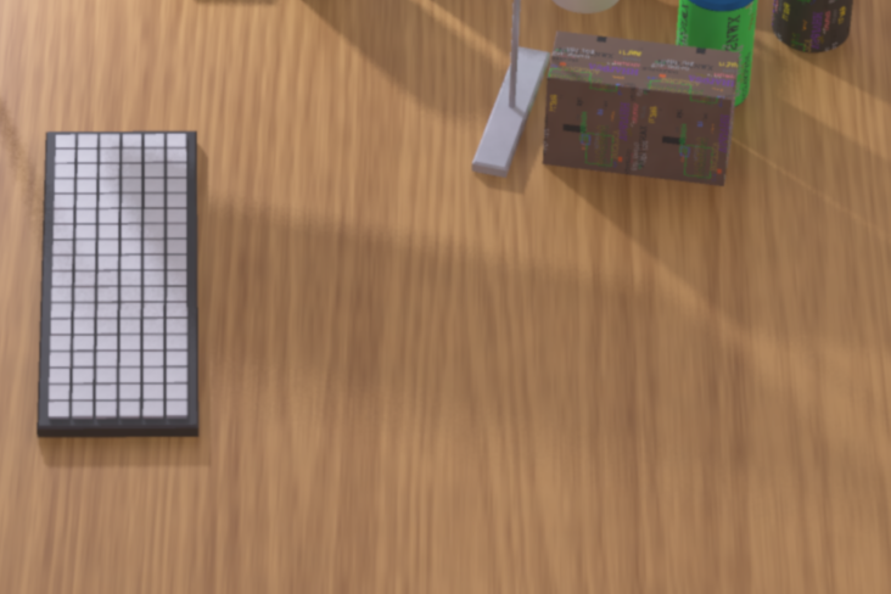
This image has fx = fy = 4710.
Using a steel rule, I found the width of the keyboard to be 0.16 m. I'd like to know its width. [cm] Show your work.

Real size = 16.0 cm (your figure)
Answer: 16.0 cm
